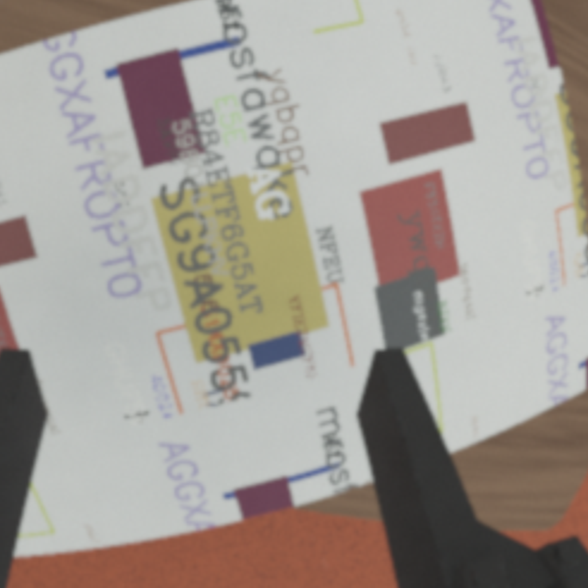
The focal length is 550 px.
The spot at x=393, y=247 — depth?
Roughly 21.2 centimetres.
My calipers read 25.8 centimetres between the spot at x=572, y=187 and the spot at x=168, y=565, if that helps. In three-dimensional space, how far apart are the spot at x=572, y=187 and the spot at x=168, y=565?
Straight line: 25.8 centimetres.
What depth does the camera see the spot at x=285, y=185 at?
It's 20.6 centimetres away.
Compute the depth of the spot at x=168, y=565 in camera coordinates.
24.2 centimetres from the camera.
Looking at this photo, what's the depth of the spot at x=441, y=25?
Depth: 20.3 centimetres.
